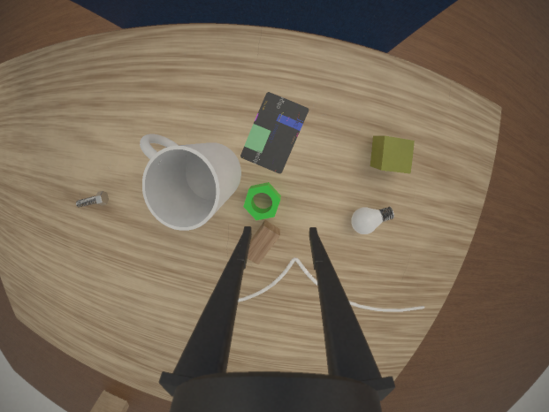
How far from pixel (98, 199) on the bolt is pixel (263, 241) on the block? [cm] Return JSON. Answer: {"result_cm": 24.6}
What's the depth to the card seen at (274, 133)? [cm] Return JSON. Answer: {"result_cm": 28.3}
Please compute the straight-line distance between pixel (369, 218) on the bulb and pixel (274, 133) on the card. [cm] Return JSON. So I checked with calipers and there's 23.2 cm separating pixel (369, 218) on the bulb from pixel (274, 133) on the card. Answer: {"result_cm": 23.2}
